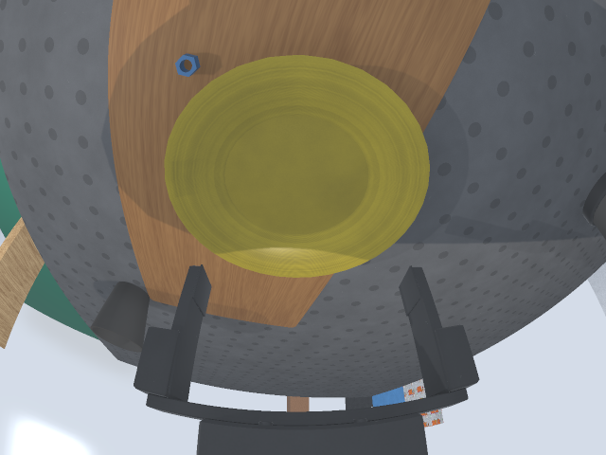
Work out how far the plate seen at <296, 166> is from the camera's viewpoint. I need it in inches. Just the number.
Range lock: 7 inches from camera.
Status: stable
7

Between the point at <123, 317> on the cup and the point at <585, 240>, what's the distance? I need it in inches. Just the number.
28.4

